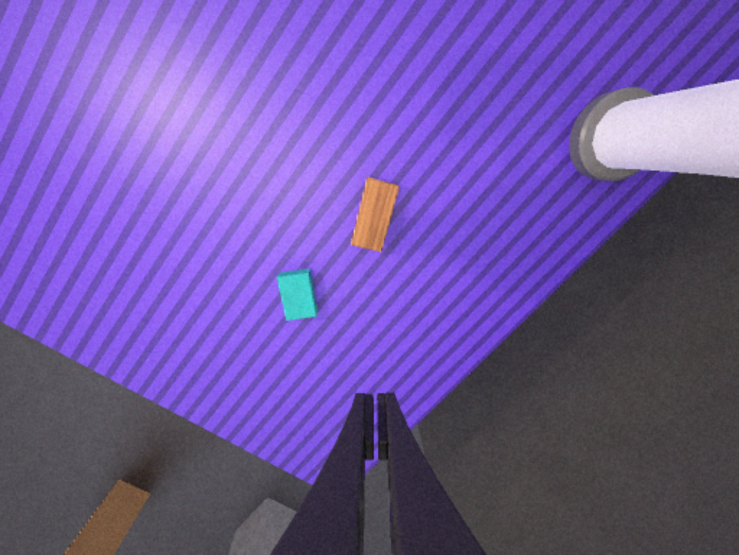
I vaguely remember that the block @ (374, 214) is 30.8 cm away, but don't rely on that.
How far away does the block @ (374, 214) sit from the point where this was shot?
Approximately 36 cm.
